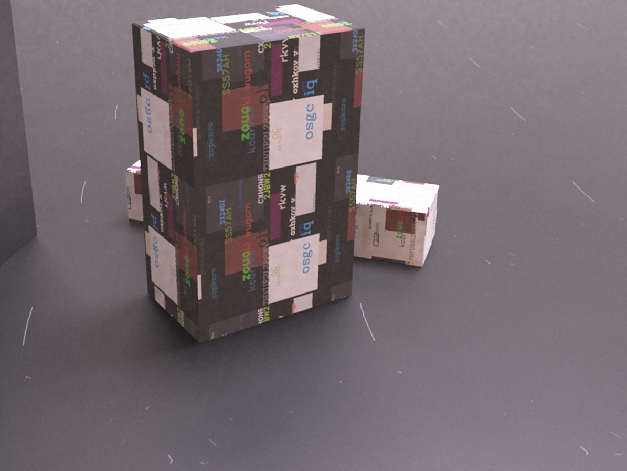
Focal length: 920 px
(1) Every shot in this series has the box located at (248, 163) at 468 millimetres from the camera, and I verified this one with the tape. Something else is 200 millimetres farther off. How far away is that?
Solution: 668 millimetres
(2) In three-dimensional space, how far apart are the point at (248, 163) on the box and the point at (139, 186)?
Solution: 171 millimetres
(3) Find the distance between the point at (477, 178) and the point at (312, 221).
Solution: 253 millimetres
